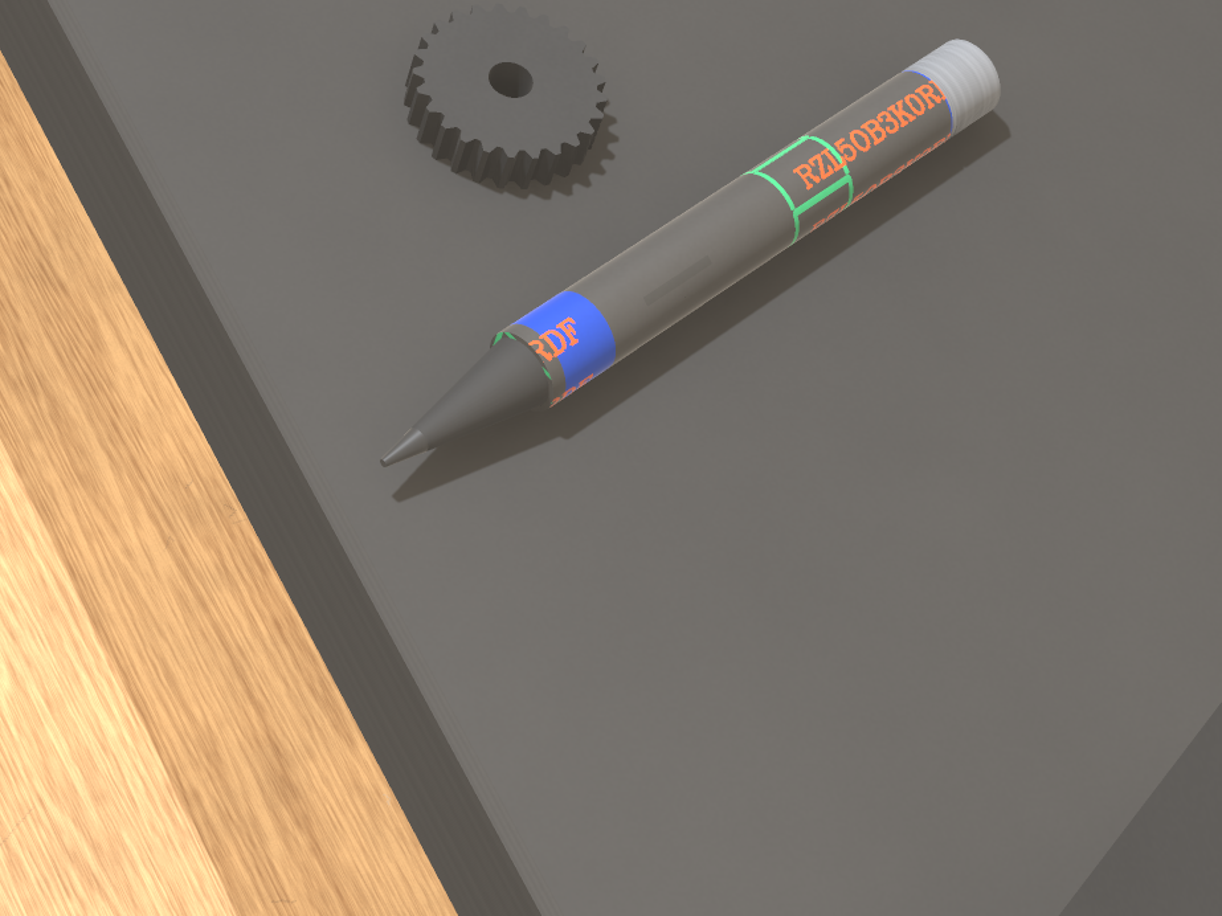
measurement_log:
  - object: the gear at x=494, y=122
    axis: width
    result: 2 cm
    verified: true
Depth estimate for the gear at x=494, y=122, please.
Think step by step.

True size ≈ 2.0 cm, as given
Edge pixels: (412, 64), (598, 129)
Apparent size = √((598 − 412)² + (129 − 64)²) = 197 px
Focal length ≈ 3440 px
Depth = focal length × true size ÷ apparent size = 3440 × 2.0 ÷ 197 = 34.9 cm
